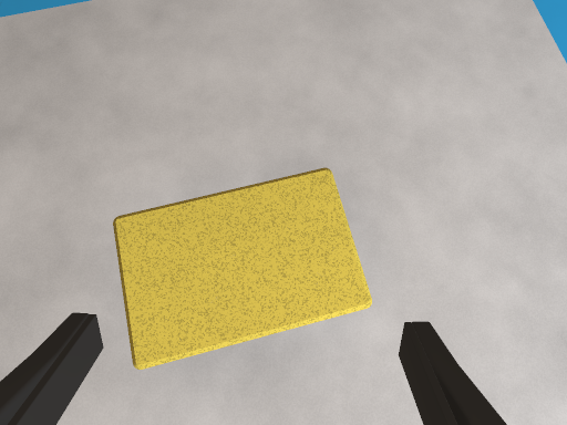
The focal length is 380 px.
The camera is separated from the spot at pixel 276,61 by 23.1 centimeters.
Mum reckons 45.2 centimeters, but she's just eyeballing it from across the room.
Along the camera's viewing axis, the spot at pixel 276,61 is 23.1 centimeters out.
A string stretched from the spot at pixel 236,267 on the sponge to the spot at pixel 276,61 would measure 13.5 centimeters.
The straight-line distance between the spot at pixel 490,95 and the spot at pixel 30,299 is 27.8 centimeters.
